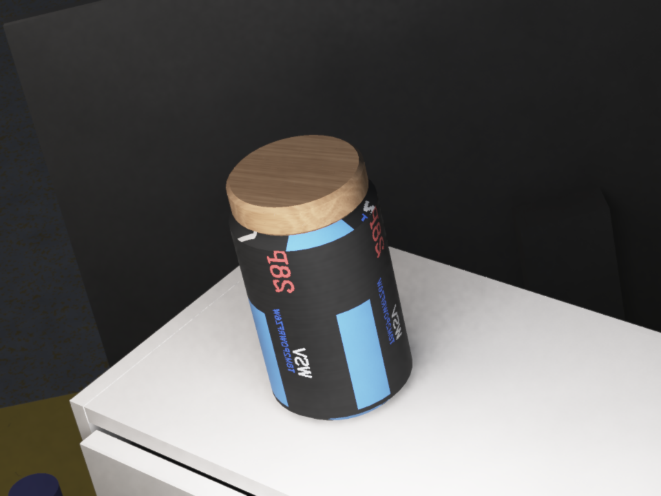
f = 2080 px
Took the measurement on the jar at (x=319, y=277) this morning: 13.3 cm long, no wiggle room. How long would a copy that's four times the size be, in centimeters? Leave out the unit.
53.2
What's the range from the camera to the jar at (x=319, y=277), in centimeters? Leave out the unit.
92.2
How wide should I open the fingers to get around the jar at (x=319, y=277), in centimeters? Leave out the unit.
6.7
